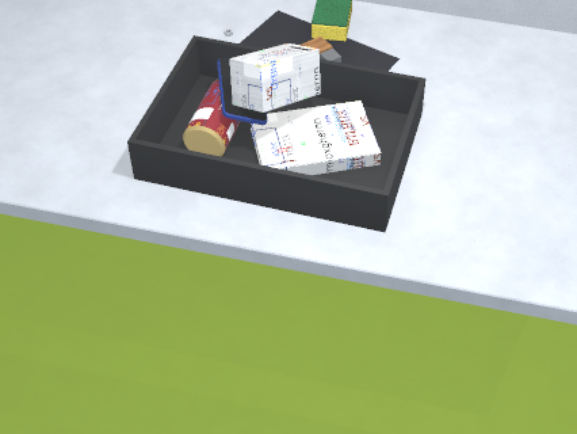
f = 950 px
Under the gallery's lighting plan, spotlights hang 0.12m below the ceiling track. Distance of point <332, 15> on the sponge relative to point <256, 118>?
Approximately 0.33m.

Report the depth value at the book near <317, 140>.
Approximately 1.43m.

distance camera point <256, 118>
Approximately 1.4m.

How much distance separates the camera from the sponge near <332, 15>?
Approximately 1.63m.

